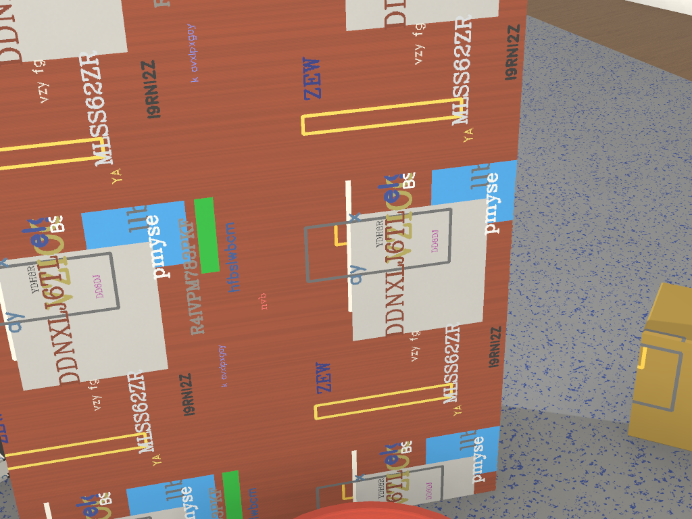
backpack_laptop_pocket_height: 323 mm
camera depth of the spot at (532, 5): 3734 mm
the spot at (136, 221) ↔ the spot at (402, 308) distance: 86 mm
